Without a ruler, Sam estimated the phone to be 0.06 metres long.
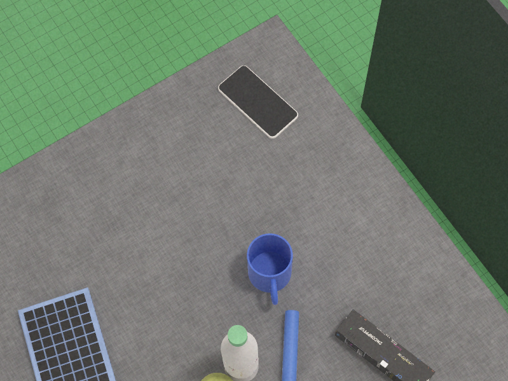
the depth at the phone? Maybe 1.85 metres.
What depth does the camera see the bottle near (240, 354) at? 1.51 metres from the camera.
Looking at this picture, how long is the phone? Around 0.15 metres long.
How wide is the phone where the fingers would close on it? 0.07 metres
